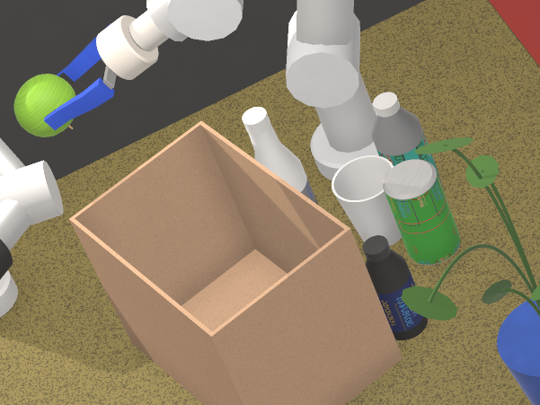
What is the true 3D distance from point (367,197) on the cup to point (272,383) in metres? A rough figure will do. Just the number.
0.4
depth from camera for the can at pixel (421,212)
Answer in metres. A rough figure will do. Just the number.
3
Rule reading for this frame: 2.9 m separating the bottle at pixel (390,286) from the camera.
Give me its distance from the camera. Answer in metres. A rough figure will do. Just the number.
2.9
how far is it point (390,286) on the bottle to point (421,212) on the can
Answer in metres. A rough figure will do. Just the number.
0.1
